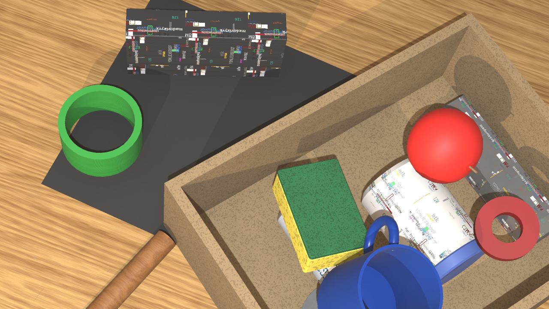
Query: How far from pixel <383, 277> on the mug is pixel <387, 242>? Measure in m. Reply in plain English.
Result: I'd say 0.102 m.
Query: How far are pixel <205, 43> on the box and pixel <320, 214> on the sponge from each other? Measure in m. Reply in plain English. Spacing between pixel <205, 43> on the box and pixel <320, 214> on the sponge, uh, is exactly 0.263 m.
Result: It comes to 0.263 m.
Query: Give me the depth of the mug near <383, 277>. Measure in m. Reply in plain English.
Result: It's 1.109 m away.
